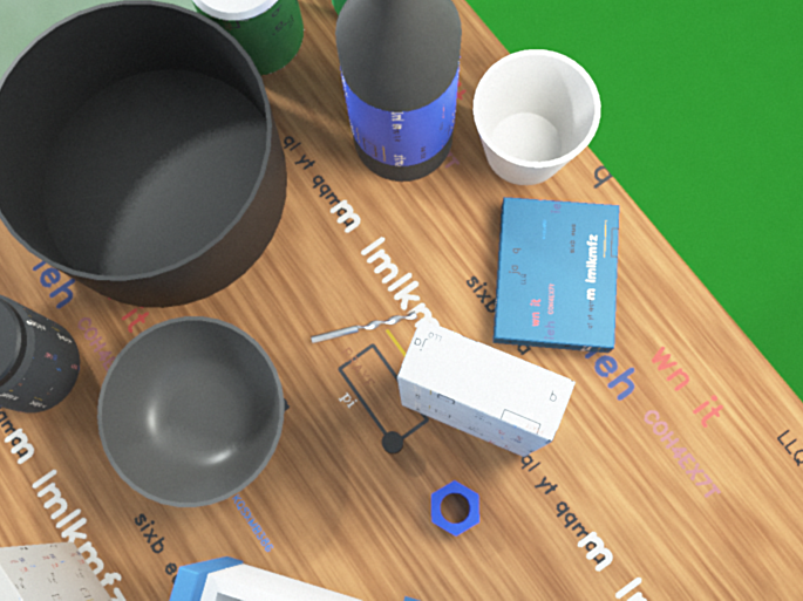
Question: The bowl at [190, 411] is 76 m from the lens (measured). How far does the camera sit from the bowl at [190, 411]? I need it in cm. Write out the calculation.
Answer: 76 m can't be right, so I'll go by the picture.
Real size ≈ 12.9 cm
Edge pixels: (97, 411), (283, 411)
Size in the image = 283 − 97 = 186 px
Focal length ≈ 1100 px
Distance = focal length × real size ÷ size in the image = 1100 × 12.9 ÷ 186 = 76.3 cm
